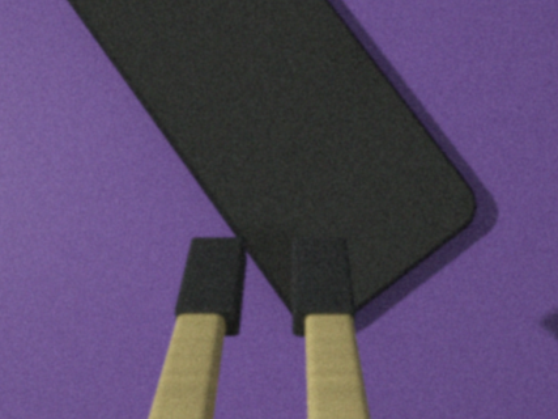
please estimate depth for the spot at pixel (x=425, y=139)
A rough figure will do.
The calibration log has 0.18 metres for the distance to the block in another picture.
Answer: About 0.17 metres
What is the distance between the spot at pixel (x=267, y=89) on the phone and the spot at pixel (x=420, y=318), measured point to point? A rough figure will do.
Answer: About 0.09 metres
